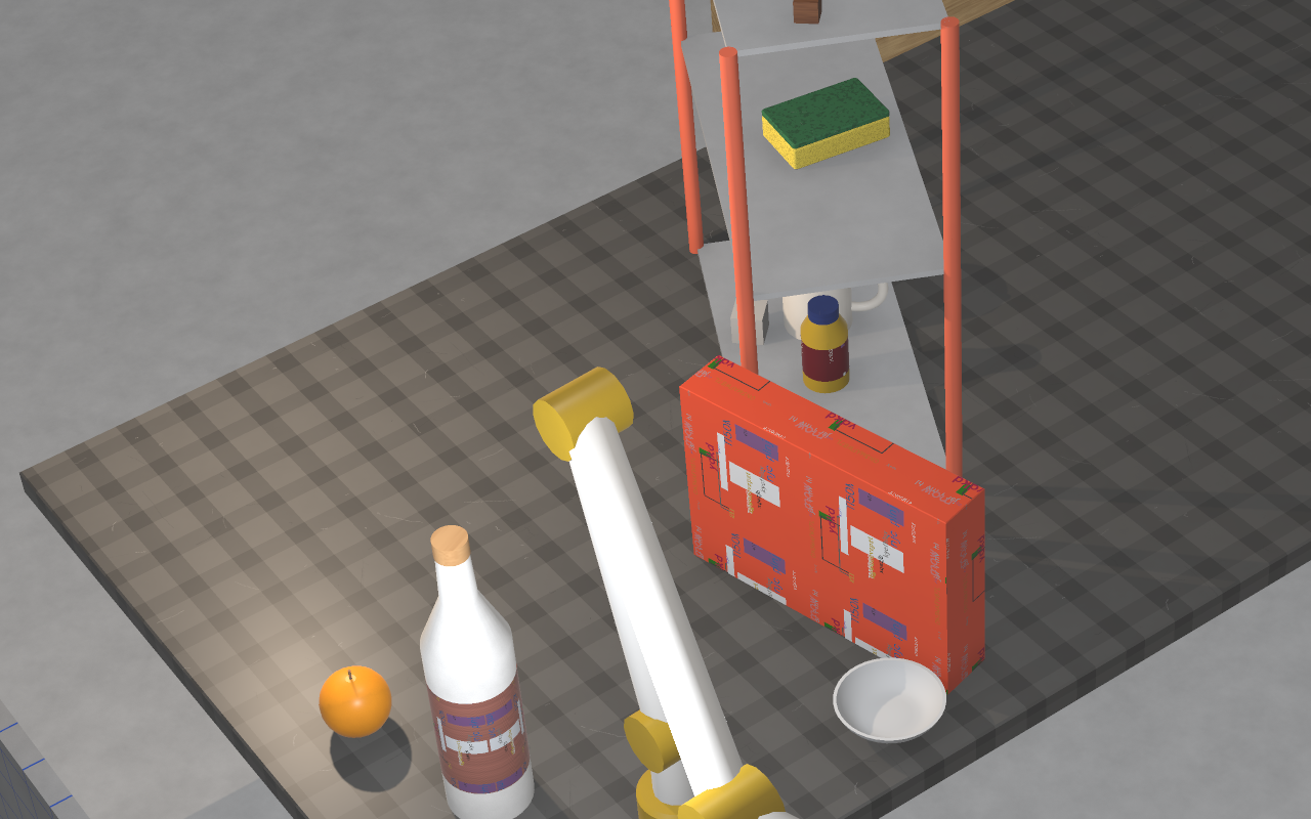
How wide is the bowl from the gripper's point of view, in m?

0.1

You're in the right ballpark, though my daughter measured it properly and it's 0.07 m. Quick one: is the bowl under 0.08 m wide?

Yes.

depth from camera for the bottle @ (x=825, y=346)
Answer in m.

2.08

